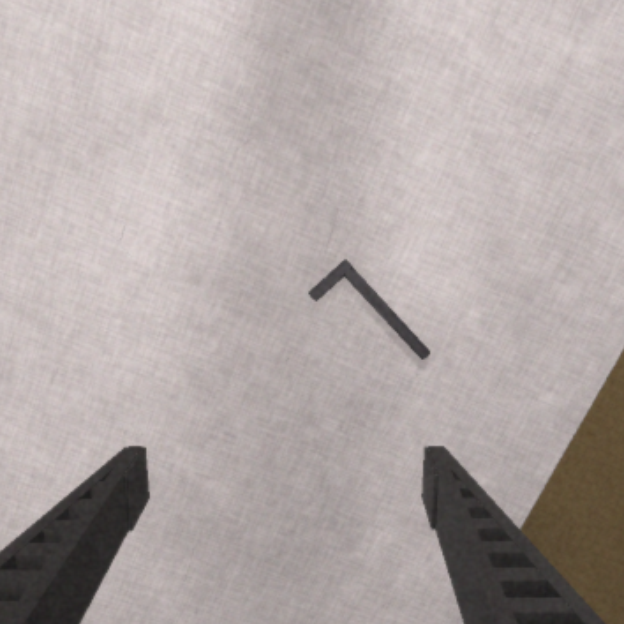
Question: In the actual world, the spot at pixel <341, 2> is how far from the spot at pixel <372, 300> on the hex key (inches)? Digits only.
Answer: 6.3

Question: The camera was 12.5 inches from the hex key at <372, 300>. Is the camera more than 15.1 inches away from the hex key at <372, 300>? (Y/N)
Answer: N

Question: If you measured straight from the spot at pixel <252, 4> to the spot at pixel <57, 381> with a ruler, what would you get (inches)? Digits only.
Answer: 9.6

